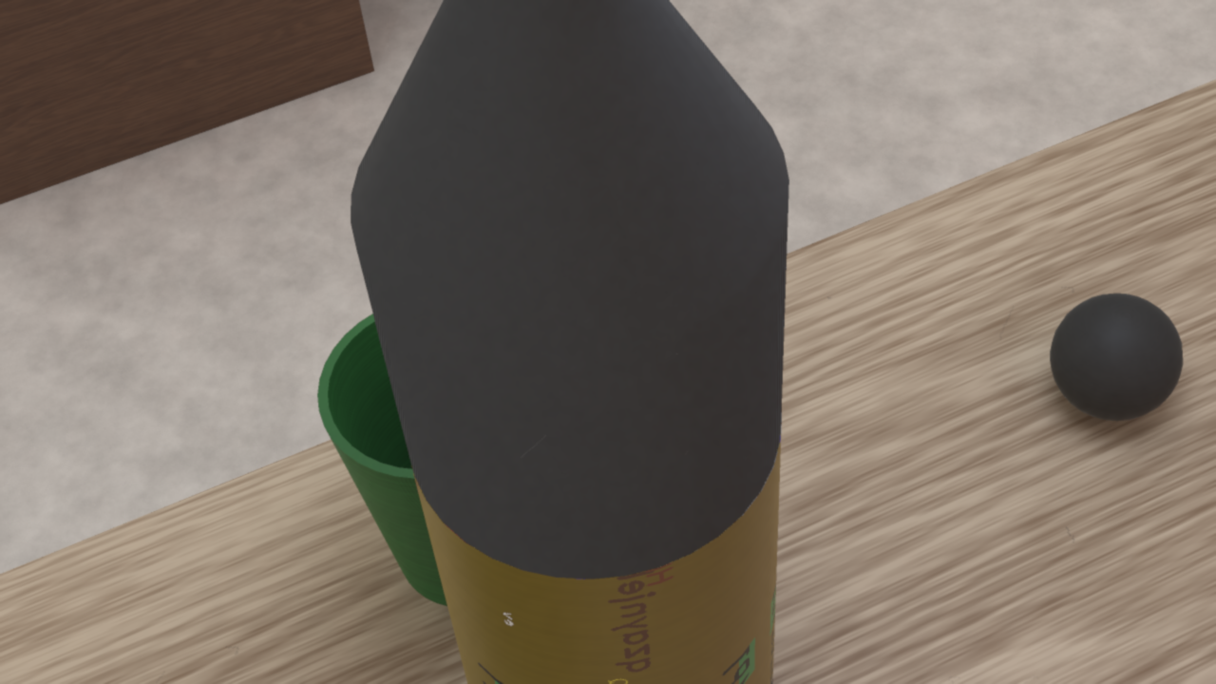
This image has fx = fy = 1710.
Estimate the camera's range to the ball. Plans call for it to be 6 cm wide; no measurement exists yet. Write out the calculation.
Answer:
Actual size: about 4.2 cm
Opposite edges: (1070, 310), (1162, 402)
Apparent size = sqrt((1162 - 1070)^2 + (402 - 310)^2) = 130 px
Depth = focal length * actual size / apparent size = 1710 * 4.2 / 130 = 55.2 cm
